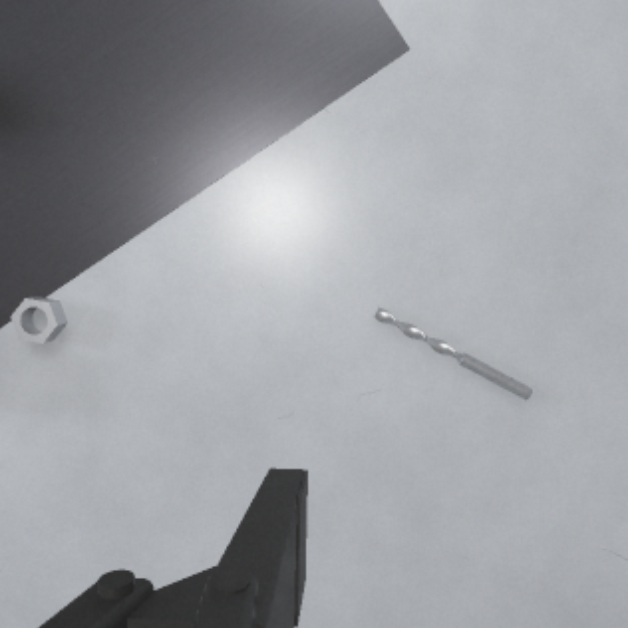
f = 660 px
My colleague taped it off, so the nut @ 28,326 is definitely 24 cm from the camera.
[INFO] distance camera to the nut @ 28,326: 24 cm
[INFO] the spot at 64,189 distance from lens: 24 cm
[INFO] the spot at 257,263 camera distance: 23 cm
